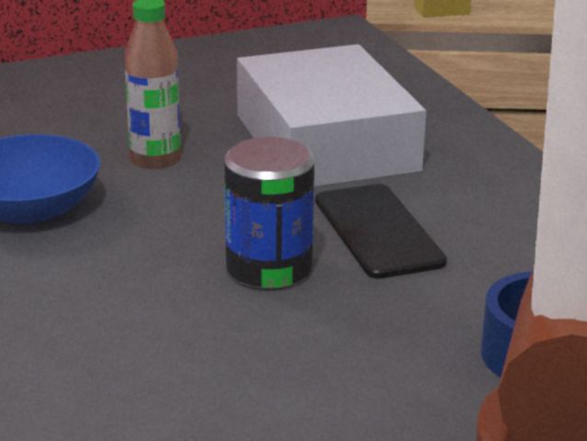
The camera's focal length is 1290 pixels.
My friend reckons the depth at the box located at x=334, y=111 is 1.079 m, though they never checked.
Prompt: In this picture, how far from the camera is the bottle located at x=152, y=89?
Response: Approx. 1.234 m.

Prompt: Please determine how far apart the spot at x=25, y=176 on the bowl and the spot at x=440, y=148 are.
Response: Approx. 0.418 m.

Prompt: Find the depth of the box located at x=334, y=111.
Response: Approx. 1.239 m.

